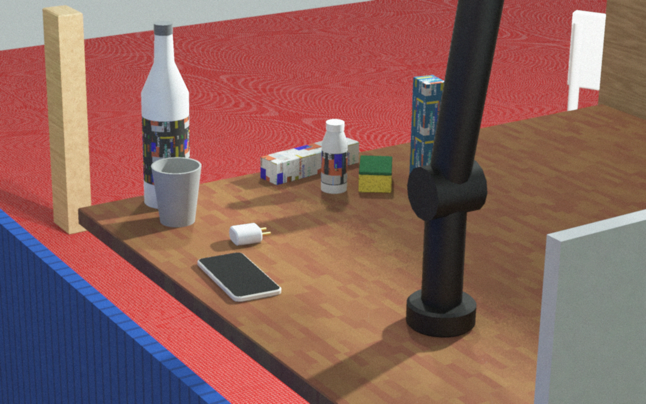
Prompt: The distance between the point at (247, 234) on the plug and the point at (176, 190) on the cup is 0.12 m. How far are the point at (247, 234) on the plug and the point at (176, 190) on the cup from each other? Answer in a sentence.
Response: No need to estimate: it's 0.12 m.

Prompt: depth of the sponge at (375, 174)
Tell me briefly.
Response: Depth: 2.14 m.

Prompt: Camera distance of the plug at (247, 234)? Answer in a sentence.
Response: The camera is 1.95 m from the plug at (247, 234).

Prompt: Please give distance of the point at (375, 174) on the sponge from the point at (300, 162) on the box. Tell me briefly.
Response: 0.12 m

